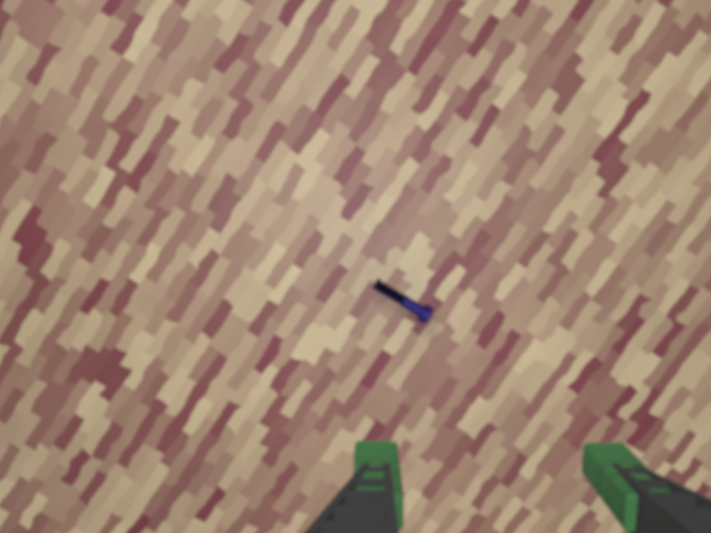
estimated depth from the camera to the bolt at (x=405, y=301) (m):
0.38
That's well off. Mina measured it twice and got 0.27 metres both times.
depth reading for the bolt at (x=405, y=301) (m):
0.27
